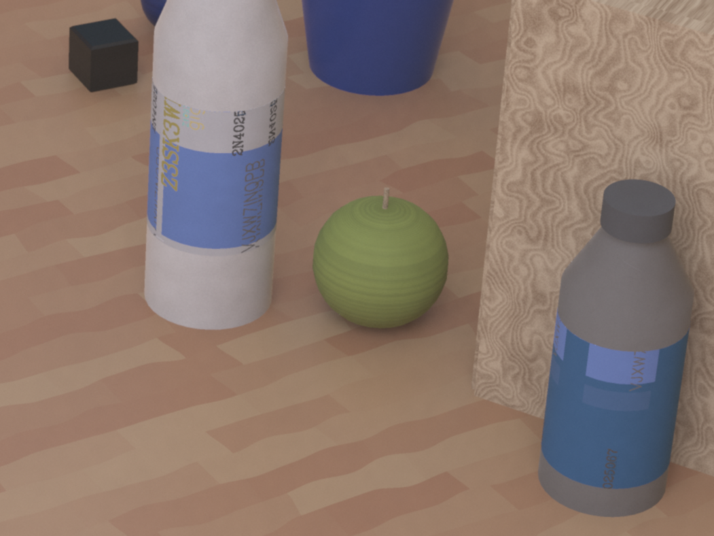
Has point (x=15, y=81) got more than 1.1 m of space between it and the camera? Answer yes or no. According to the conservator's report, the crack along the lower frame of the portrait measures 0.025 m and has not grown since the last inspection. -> Yes.
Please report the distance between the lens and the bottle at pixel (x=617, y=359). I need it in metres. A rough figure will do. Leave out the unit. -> 1.3
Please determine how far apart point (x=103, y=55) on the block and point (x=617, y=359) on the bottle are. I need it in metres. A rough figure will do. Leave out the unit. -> 0.4
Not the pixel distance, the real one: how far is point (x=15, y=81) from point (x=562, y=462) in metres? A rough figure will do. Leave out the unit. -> 0.4
